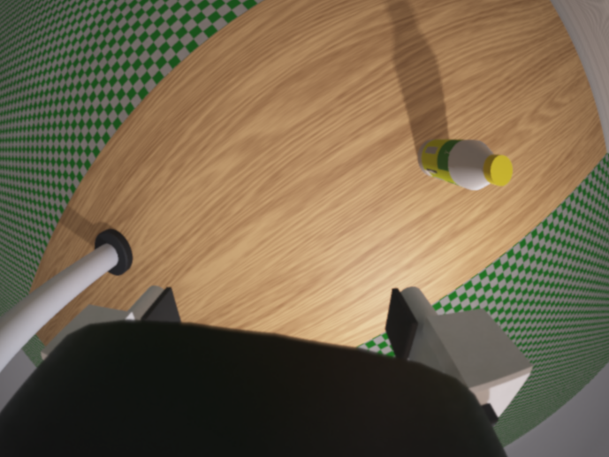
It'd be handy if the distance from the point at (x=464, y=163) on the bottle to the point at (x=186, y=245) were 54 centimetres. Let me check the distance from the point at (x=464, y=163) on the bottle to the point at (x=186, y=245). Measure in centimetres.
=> ~40.9 centimetres
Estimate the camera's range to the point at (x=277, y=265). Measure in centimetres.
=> ~40.5 centimetres
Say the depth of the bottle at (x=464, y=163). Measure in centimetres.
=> ~22.9 centimetres
